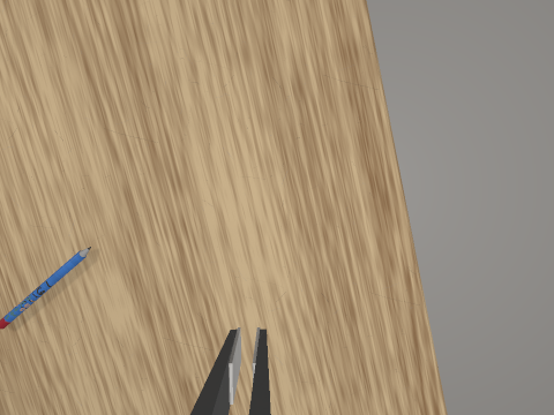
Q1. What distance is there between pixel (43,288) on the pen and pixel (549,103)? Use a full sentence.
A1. The direct distance between pixel (43,288) on the pen and pixel (549,103) works out to 1.116 m.

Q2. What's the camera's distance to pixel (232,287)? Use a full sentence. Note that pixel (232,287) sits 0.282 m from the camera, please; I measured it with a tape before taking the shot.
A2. The depth of pixel (232,287) is 0.282 m.

